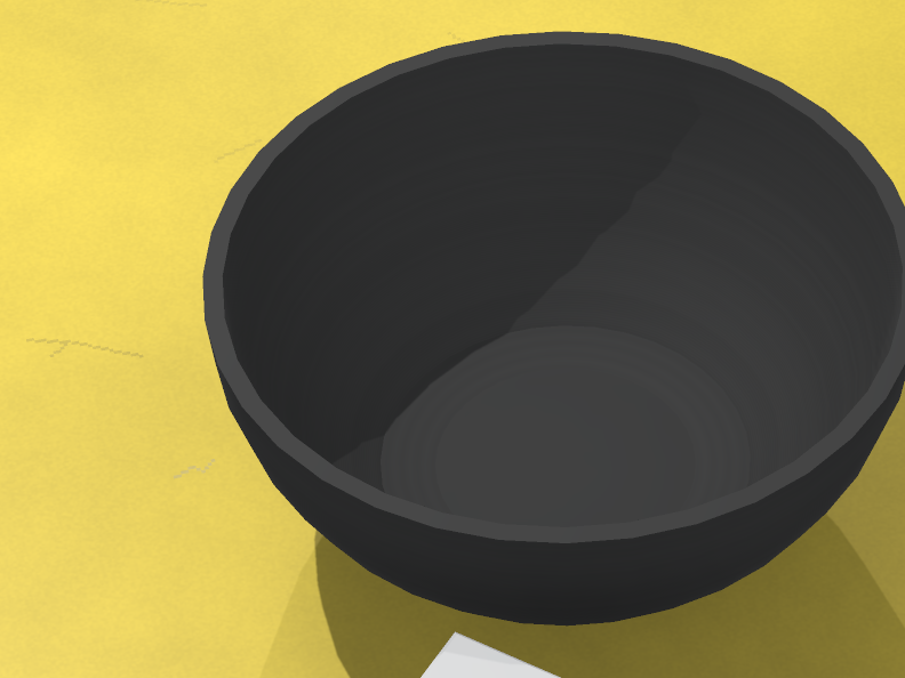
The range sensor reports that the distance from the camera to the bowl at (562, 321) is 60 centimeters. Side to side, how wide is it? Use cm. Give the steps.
Distance = 60.0 cm (from the question)
Endpoints: (207, 255), (901, 393)
Span in pixels = sqrt((901 - 207)^2 + (393 - 255)^2) = 708 px
Focal length: about 4060 px
Real span = distance * span in pixels / focal length = 60.0 * 708 / 4060 = 10.5 cm
